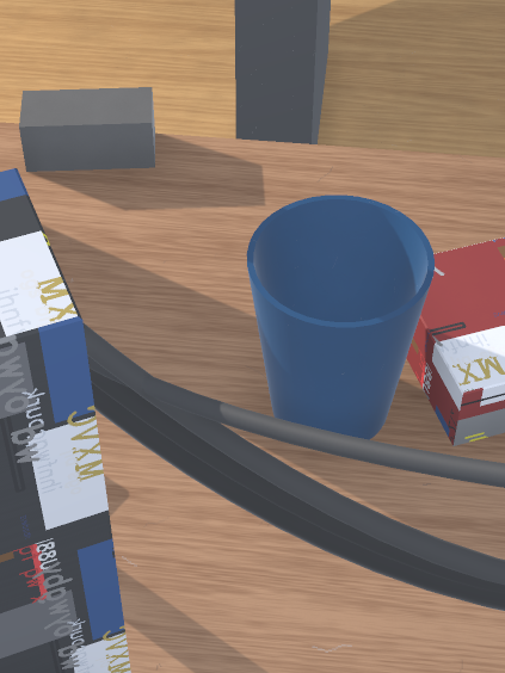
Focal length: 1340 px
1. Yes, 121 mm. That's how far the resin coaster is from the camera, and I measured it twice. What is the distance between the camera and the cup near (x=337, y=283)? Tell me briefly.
Maybe 652 mm.
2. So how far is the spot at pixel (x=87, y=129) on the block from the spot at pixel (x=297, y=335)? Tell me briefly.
I'd say 247 mm.
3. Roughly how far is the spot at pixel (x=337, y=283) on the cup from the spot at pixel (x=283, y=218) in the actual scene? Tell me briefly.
Estimated: 53 mm.
